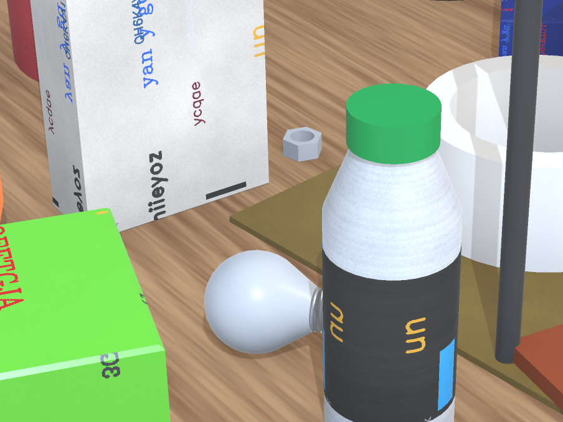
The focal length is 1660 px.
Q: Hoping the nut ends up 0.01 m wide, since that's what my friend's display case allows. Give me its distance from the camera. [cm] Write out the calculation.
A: Physical size ≈ 1.7 cm
Edges: (283, 144), (321, 144)
Size in the image = 321 - 283 = 38 px
Depth = focal length · physical size / size in the image = 1660 · 1.7 / 38 = 74.3 cm
